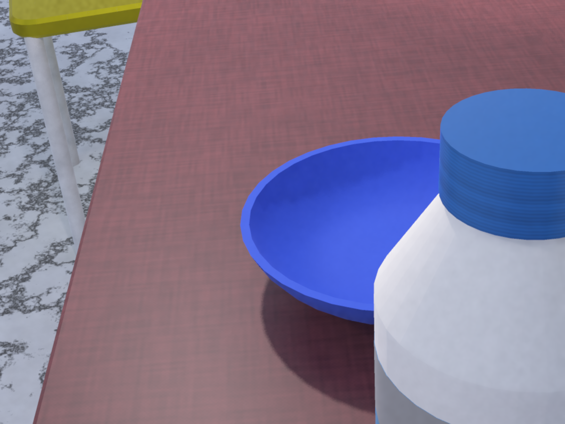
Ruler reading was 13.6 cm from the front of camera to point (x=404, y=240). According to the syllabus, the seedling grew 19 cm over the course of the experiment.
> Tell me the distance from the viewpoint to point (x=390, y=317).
13 cm from the camera.
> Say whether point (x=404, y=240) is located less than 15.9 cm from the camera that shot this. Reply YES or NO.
YES.
